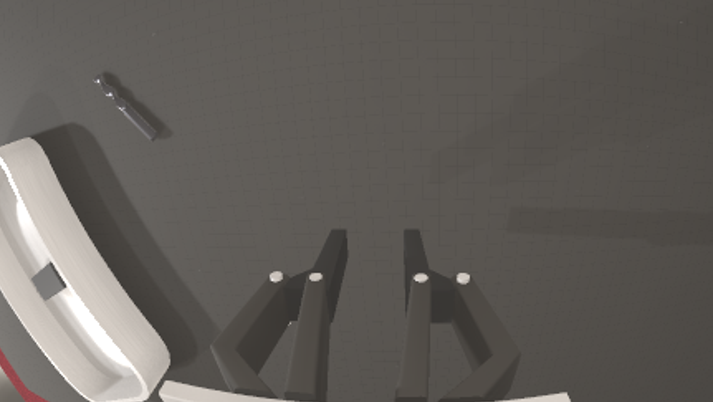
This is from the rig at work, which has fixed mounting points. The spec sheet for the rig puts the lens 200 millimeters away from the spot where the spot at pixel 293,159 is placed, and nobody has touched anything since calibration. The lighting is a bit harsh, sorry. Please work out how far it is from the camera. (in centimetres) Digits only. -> 20
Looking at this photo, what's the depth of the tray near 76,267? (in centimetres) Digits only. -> 22.6
